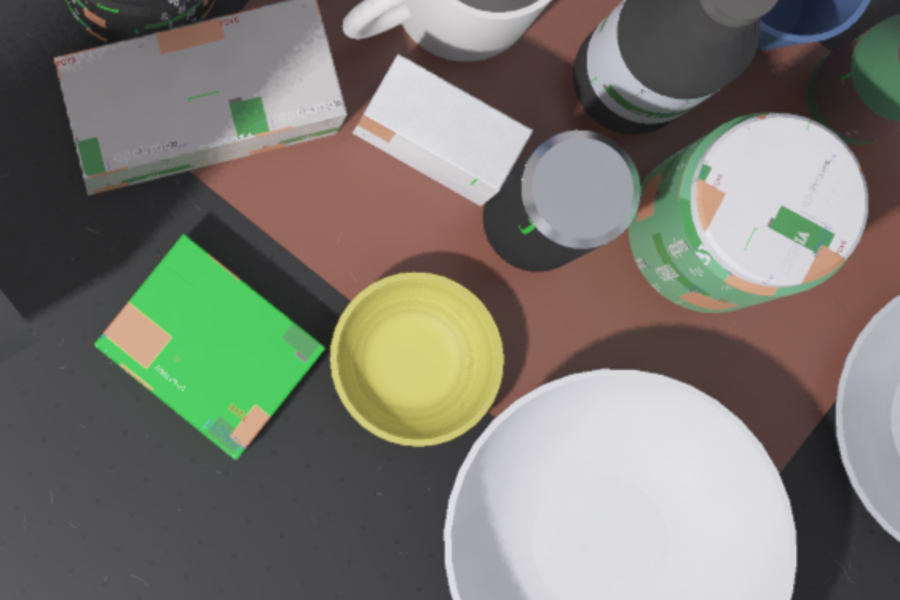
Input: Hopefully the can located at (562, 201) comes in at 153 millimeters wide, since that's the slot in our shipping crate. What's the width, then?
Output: 50 millimeters
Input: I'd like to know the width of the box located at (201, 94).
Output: 66 millimeters
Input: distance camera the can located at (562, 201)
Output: 1069 millimeters
